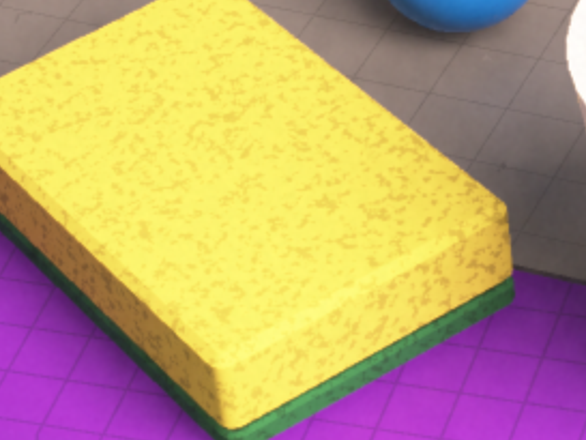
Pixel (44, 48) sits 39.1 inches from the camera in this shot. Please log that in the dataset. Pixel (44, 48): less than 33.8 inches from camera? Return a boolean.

False

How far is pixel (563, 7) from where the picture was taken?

38.5 inches

